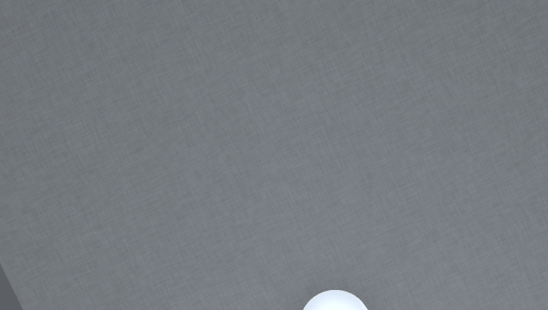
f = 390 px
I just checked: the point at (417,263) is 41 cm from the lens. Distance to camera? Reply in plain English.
The answer is 41 cm.
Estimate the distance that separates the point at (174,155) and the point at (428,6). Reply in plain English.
Straight line: 30 cm.
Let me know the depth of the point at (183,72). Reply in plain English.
Depth: 40 cm.
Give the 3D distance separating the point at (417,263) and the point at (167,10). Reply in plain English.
Straight line: 37 cm.
